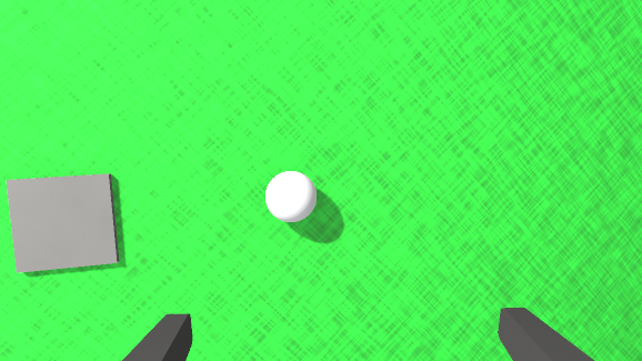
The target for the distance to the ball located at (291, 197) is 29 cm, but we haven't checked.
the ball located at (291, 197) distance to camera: 20.8 cm
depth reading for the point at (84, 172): 21.3 cm
